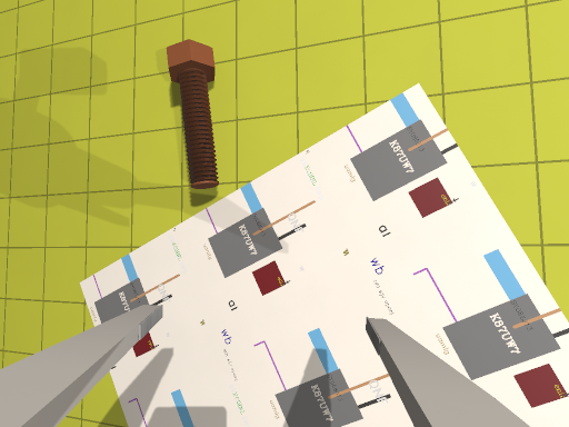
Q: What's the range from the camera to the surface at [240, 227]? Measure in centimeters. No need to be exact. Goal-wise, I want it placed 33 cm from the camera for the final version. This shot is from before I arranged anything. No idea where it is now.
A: 24
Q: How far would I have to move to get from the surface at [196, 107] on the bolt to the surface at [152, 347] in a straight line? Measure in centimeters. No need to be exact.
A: 18
